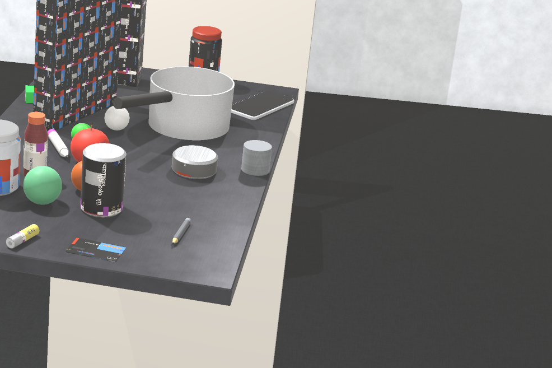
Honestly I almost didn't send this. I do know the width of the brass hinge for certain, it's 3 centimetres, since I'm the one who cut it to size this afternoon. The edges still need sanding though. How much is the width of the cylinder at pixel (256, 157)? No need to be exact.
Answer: Around 5 centimetres across.
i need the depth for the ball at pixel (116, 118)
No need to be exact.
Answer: I'd estimate 252 centimetres.
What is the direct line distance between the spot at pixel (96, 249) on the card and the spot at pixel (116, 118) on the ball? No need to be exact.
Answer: ~50 centimetres
